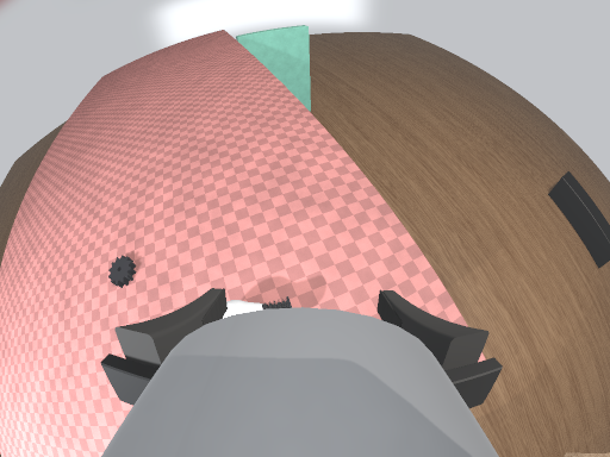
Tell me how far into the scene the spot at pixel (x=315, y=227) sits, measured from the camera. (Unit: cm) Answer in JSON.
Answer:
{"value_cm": 30.5}
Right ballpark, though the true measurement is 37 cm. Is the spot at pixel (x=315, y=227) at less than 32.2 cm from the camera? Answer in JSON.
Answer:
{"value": false}
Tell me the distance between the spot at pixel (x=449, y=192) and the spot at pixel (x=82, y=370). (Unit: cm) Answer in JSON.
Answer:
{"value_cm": 206.9}
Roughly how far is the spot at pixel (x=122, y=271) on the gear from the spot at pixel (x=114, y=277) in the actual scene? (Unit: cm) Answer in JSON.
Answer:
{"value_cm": 1.7}
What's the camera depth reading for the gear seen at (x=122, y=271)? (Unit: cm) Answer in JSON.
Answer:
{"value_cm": 31.7}
